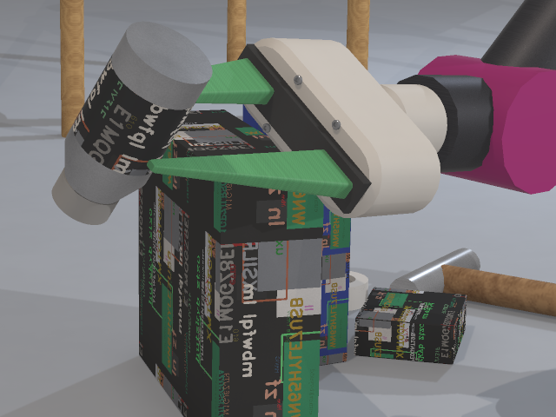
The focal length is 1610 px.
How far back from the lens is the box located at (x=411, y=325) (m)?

1.12

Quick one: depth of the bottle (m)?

0.705

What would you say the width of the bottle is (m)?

0.042

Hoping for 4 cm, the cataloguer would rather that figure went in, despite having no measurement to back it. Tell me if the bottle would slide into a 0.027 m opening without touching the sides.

No

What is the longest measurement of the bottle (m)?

0.099

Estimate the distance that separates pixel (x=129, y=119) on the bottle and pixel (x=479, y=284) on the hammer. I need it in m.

0.606

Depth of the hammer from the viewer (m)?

1.248

